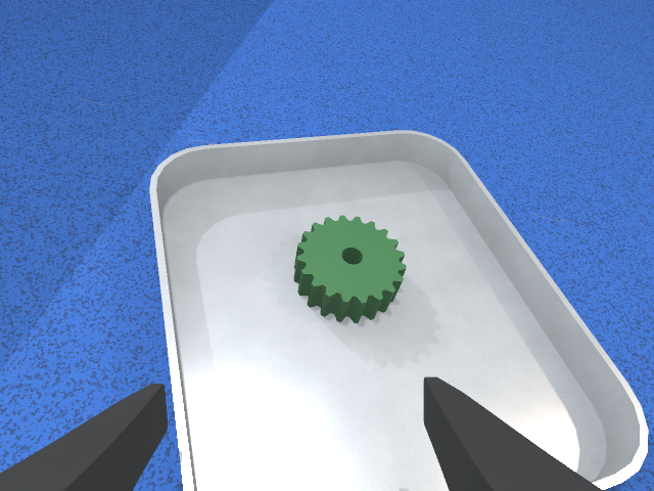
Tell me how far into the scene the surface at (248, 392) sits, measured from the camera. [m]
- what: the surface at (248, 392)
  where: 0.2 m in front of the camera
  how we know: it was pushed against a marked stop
0.2 m
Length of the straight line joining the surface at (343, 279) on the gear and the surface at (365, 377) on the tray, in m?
about 0.047 m
